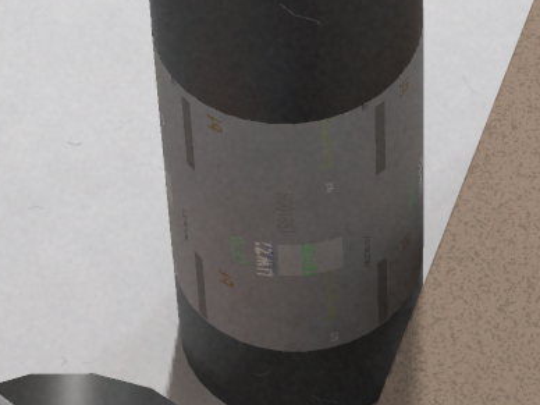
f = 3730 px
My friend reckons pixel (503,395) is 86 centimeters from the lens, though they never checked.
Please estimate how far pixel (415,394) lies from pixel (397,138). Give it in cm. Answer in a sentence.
They're about 7.2 centimeters apart.
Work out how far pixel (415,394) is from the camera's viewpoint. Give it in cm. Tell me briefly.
Around 104.6 centimeters.
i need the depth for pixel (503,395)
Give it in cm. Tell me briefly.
Estimated at 104.5 centimeters.
